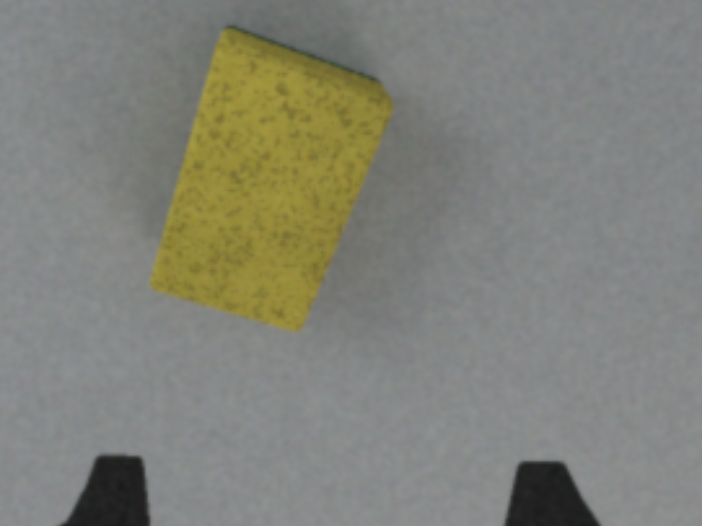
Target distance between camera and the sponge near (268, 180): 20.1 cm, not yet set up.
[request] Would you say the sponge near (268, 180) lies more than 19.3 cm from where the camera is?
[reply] Yes
